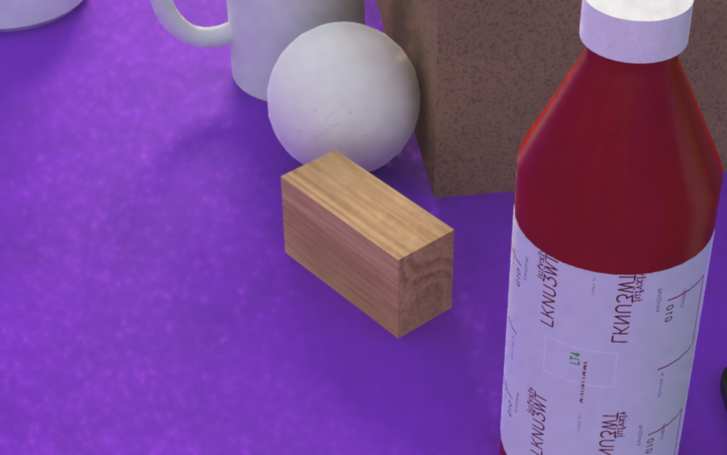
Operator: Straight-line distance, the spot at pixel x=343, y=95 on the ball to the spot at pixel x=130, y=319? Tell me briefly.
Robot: roughly 12.7 centimetres
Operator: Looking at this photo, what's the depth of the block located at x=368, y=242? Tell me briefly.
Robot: 55.9 centimetres from the camera.
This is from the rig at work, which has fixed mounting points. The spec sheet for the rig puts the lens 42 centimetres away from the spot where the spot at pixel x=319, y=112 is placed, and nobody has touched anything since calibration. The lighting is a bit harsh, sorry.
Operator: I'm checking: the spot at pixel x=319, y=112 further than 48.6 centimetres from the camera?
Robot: No.
